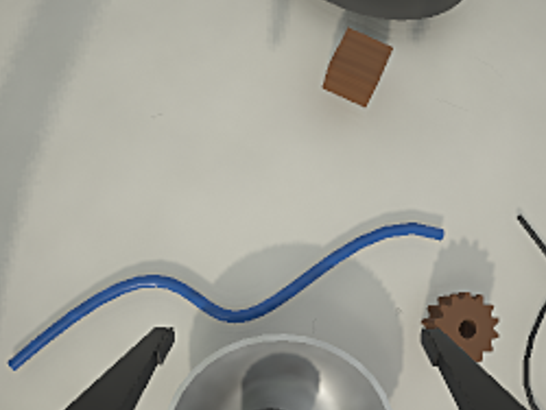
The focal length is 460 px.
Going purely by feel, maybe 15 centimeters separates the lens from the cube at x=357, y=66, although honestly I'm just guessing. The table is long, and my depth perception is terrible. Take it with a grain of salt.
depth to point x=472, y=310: 22 centimeters
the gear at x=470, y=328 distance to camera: 23 centimeters
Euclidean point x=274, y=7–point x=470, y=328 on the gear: 23 centimeters
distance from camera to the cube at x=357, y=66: 24 centimeters
